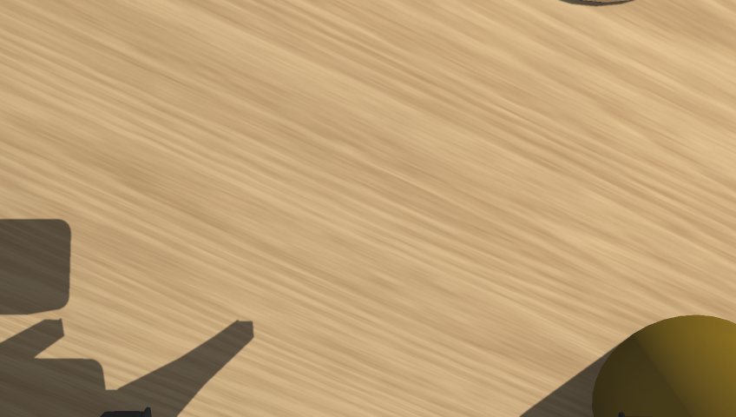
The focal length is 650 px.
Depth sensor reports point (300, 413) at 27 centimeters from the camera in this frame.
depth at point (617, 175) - 24 centimeters.
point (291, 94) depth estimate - 23 centimeters.
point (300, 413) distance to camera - 27 centimeters.
